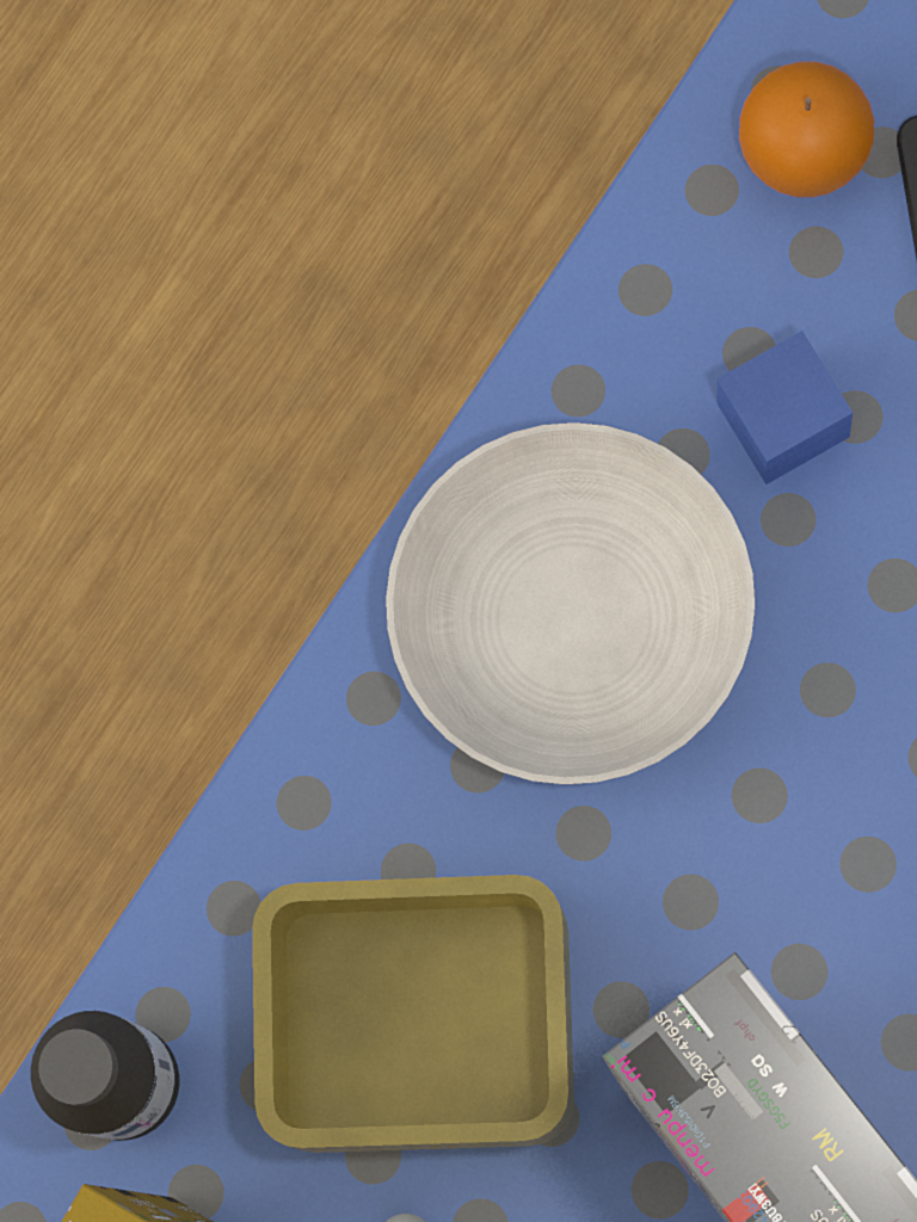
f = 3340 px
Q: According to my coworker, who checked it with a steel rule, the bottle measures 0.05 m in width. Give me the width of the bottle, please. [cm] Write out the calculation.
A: Actual span = 5.0 cm (given)
Answer: 5.0 cm
